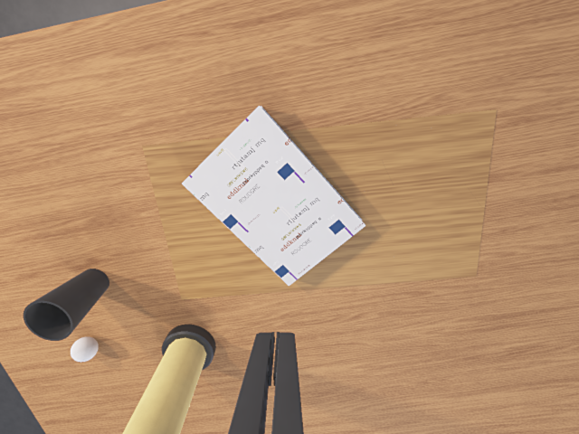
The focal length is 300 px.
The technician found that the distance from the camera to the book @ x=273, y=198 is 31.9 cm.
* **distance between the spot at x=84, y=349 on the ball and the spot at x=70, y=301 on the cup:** 11.5 cm
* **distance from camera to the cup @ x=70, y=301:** 31.1 cm
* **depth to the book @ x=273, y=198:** 31.9 cm
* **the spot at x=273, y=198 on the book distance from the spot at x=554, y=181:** 30.7 cm
